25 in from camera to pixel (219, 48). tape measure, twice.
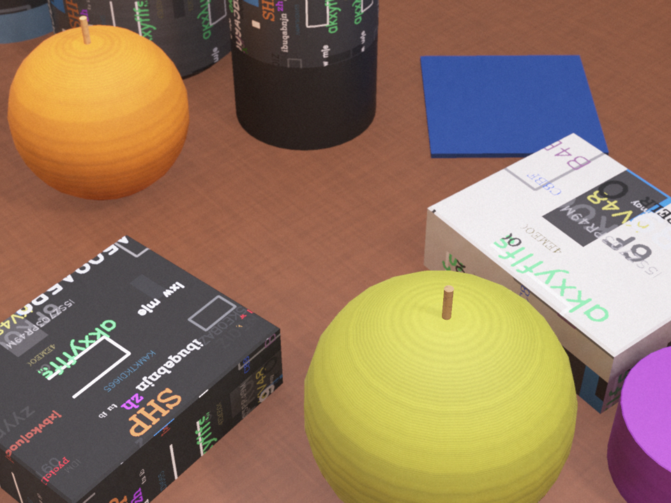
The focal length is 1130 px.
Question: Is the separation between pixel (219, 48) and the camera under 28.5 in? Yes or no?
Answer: Yes

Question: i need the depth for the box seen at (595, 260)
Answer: About 18.7 in

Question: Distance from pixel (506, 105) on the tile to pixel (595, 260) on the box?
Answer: About 6.5 in

